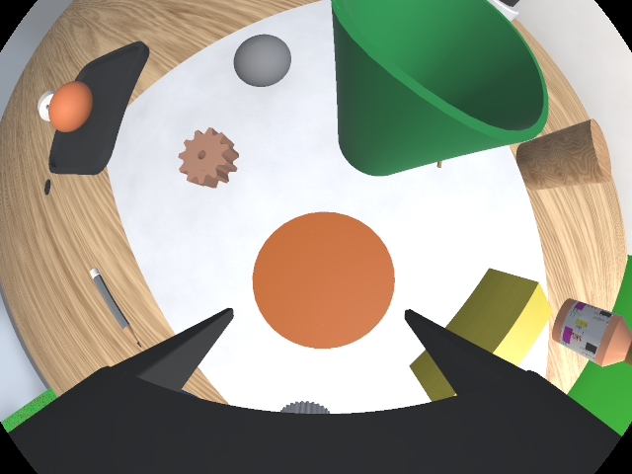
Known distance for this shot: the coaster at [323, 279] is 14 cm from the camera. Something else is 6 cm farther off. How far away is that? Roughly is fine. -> 20 cm
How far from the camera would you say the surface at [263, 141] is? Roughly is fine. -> Approximately 14 cm
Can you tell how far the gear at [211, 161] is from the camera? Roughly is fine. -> Approximately 12 cm
